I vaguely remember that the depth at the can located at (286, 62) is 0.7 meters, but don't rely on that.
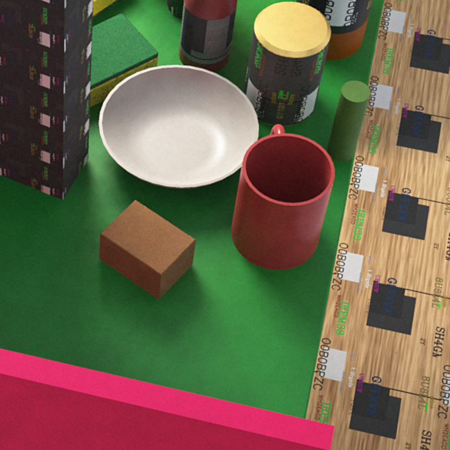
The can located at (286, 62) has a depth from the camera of 1.4 meters.
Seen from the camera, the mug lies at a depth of 1.4 meters.
